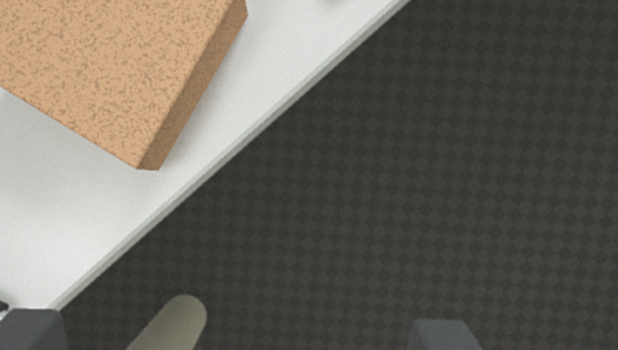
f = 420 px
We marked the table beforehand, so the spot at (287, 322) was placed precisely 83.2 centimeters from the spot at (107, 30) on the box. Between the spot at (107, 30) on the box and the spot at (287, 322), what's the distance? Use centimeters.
83.2 cm.

